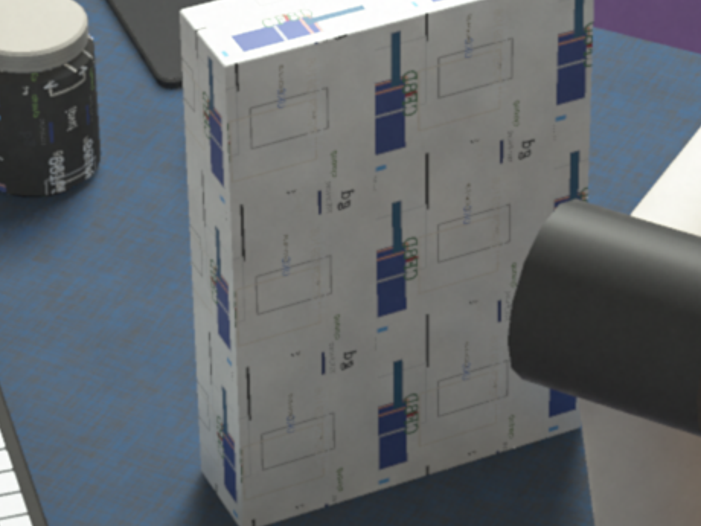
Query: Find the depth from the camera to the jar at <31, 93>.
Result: Roughly 2.12 m.
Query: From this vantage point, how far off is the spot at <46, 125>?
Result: Roughly 2.14 m.
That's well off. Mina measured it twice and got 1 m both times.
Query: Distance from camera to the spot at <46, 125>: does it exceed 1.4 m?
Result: No.
